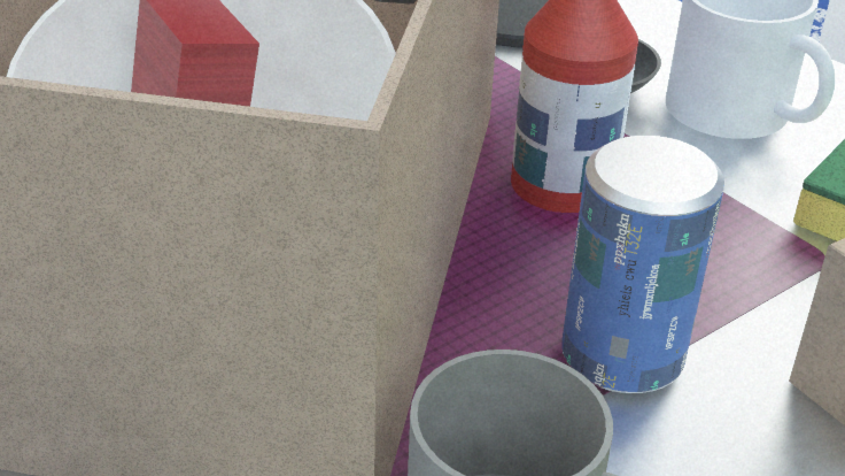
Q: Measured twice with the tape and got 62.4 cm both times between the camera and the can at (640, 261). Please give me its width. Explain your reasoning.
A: Depth ≈ 62.4 cm (your figure)
Opposite edges: (574, 251), (703, 277)
Size in pixels = sqrt((703 - 574)^2 + (277 - 251)^2) = 132 px
Focal length ≈ 1260 px
True size = depth * size in pixels / focal length = 62.4 * 132 / 1260 = 6.5 cm
